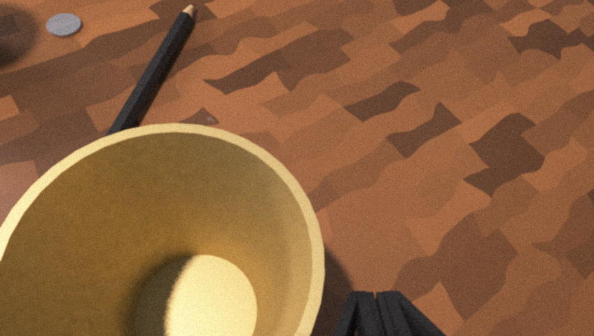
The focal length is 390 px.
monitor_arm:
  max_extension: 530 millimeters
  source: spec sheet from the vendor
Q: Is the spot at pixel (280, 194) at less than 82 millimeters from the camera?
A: no
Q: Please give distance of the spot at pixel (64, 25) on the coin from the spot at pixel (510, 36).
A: around 290 millimeters
